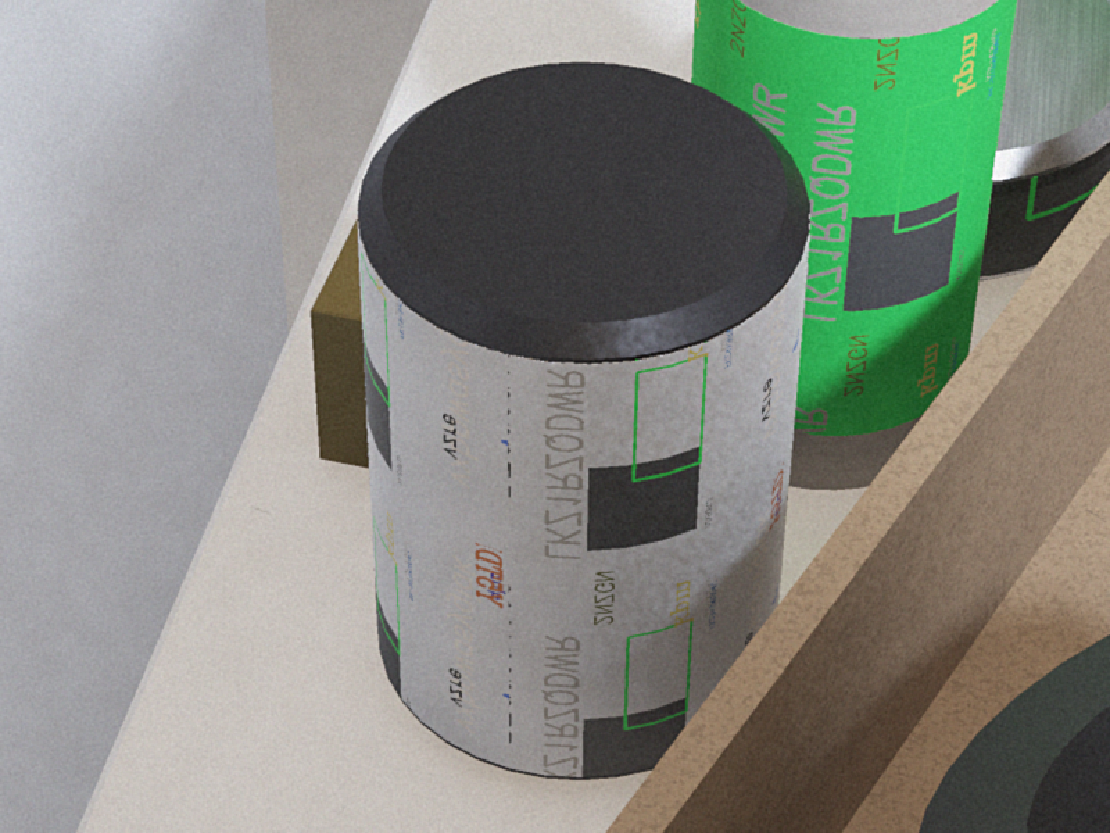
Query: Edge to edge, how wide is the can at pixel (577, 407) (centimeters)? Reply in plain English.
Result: The width of the can at pixel (577, 407) is 7.2cm.
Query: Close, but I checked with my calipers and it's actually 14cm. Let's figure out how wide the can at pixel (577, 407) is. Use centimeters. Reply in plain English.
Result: Width-wise, the can at pixel (577, 407) comes in at 14cm.
